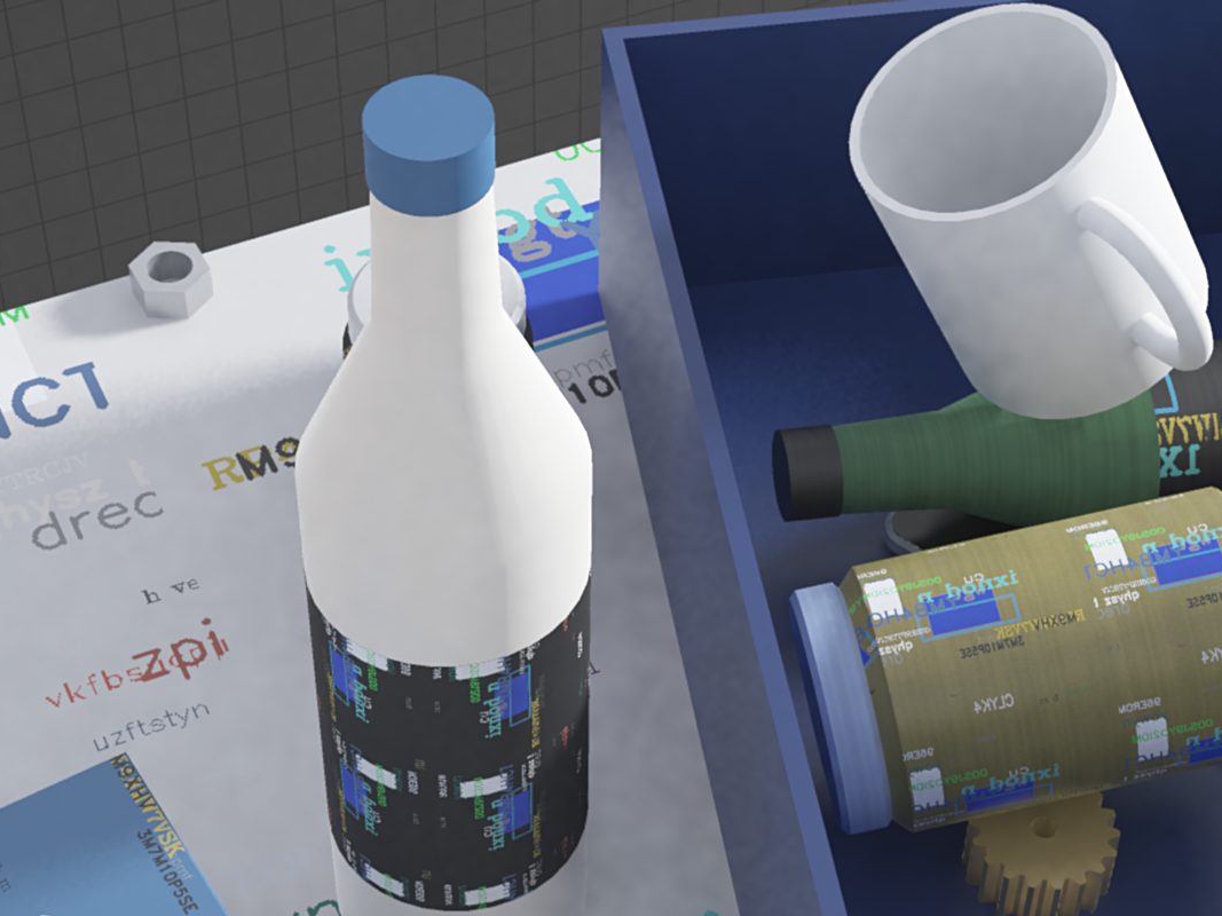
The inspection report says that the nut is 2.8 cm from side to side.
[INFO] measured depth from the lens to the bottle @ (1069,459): 91.4 cm
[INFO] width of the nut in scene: 2.8 cm
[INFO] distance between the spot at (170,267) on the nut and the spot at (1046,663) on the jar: 38.4 cm
